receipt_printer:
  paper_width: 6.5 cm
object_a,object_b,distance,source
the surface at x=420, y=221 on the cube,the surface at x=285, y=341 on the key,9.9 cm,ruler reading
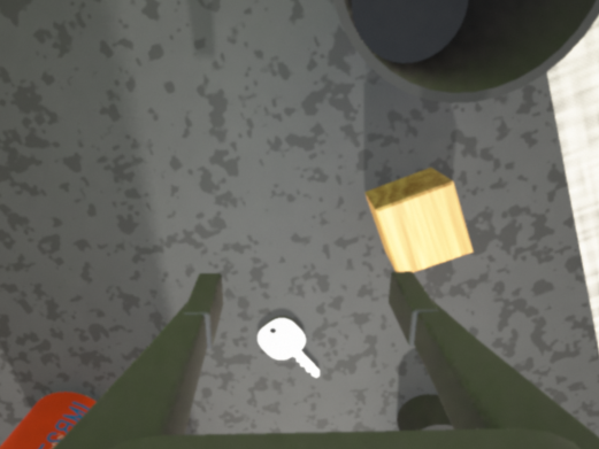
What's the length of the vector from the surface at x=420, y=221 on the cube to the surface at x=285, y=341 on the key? 9.9 cm
